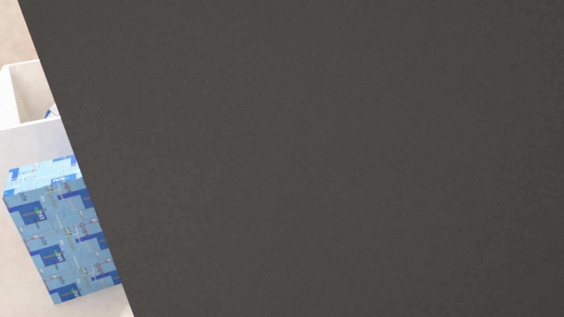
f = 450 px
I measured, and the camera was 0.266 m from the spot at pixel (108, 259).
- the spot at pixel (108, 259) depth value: 0.266 m
